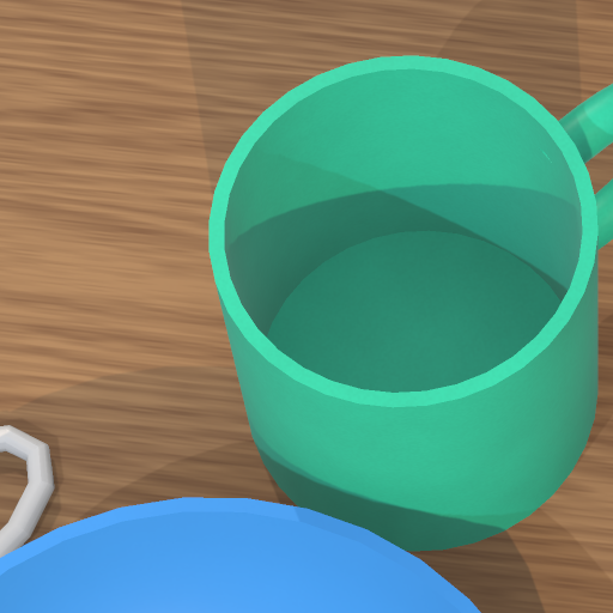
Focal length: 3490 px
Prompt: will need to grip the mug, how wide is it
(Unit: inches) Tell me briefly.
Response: Around 3.1 in across.

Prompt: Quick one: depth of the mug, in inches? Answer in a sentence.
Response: I'd estimate 29.4 in.

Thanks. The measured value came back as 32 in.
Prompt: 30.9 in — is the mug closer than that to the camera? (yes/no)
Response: no

